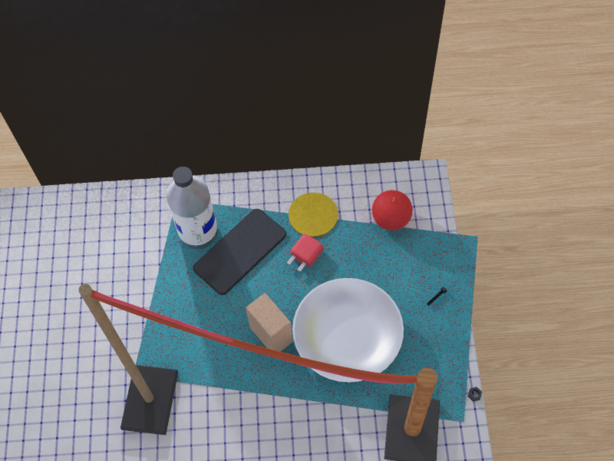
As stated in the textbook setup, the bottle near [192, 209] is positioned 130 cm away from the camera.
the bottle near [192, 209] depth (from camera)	130 cm
